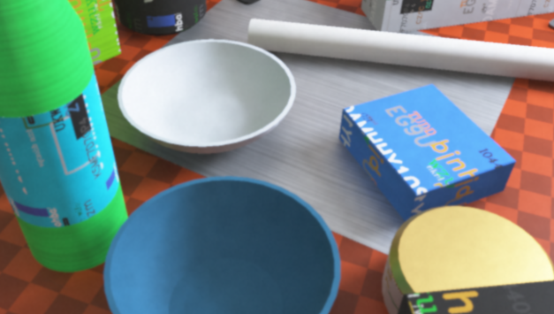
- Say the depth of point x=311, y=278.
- 0.311 meters.
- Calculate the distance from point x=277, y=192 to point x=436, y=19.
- 0.289 meters.
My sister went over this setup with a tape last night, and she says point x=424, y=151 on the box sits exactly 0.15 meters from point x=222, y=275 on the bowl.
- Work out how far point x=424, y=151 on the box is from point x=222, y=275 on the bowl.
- 0.15 meters.
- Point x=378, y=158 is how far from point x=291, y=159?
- 0.063 meters.
